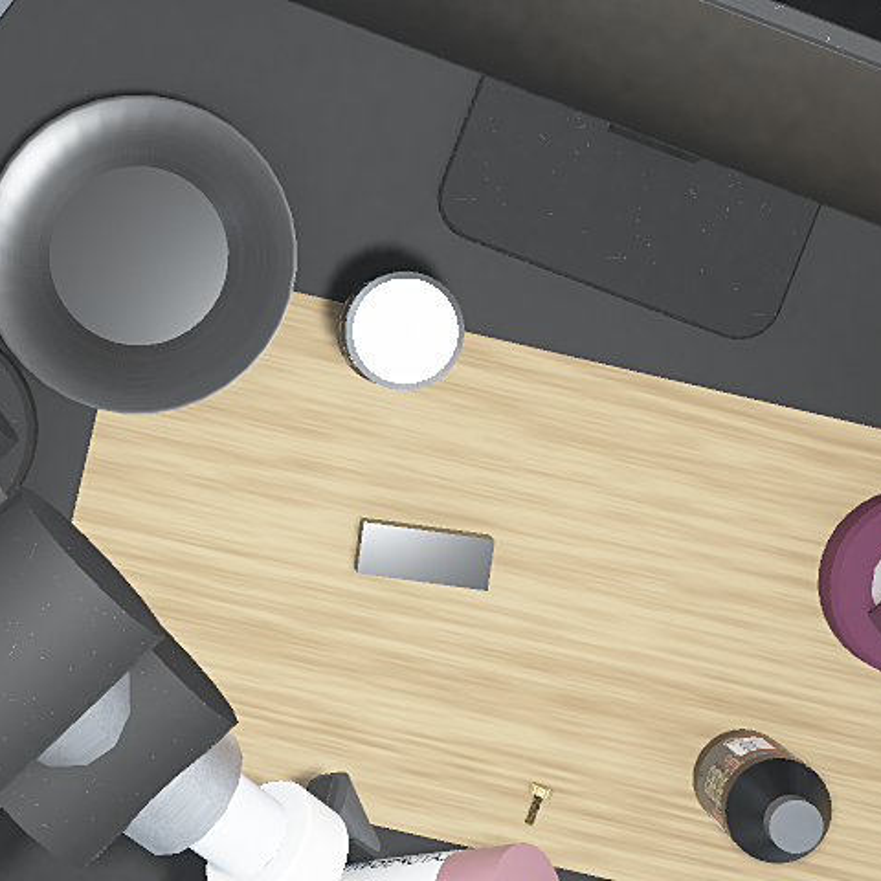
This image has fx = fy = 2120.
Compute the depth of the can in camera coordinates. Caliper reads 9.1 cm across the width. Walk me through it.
Actual span ~ 9.1 cm (as stated)
Edge pixels: (336, 331), (463, 331)
Span in pixels = 463 - 336 = 127 px
Distance = focal length * actual span / span in pixels = 2120 * 9.1 / 127 = 151.9 cm
